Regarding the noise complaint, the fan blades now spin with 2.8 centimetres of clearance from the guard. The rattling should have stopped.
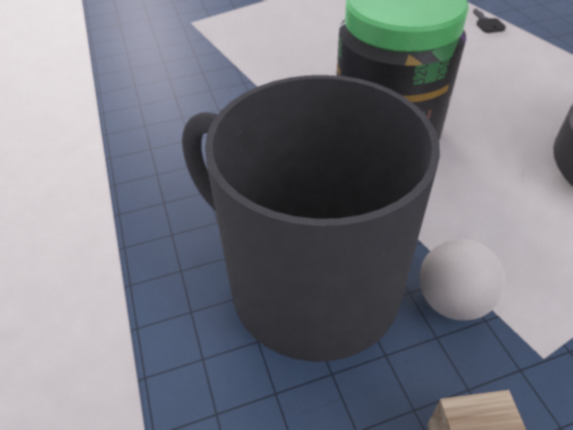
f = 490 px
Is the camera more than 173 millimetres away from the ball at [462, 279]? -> Yes
